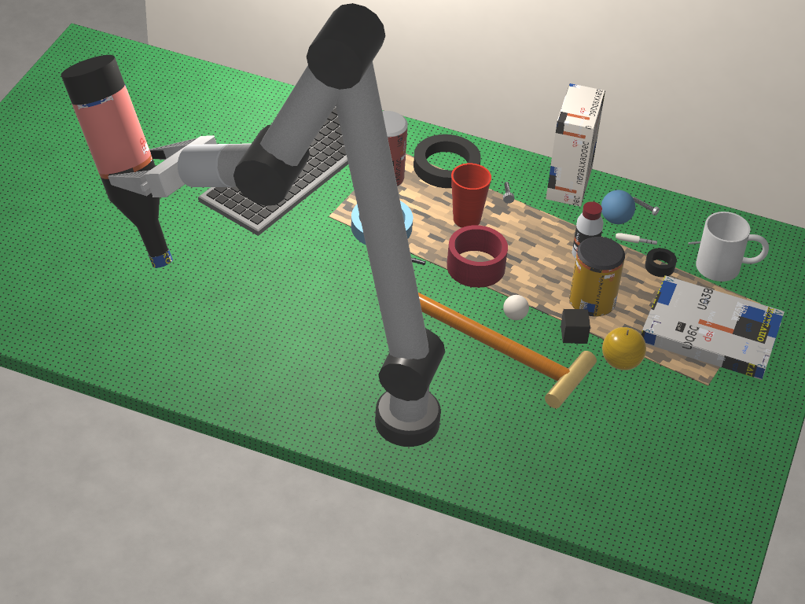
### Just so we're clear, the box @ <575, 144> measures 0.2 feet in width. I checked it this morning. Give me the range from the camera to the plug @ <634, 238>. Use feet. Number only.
8.3

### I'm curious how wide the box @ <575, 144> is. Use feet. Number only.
0.2

